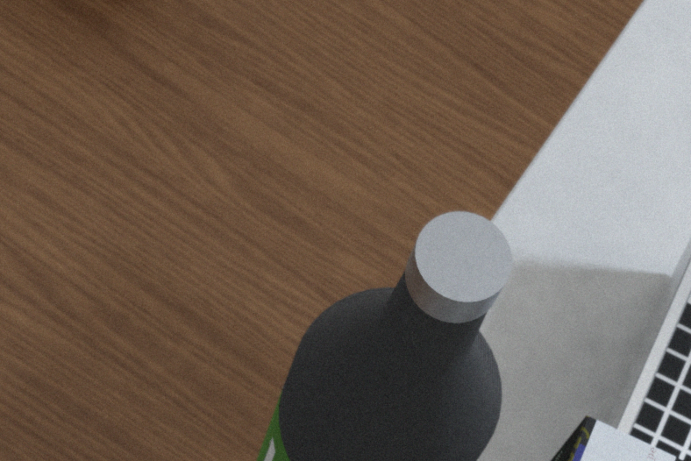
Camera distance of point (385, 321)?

0.651 metres

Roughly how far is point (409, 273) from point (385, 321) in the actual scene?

0.04 metres

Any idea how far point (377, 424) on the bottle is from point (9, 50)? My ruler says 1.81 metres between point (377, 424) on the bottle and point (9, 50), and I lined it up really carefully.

1.81 metres

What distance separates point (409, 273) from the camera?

0.636 metres

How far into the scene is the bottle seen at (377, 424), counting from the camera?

0.699 metres

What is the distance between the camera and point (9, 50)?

2.437 metres

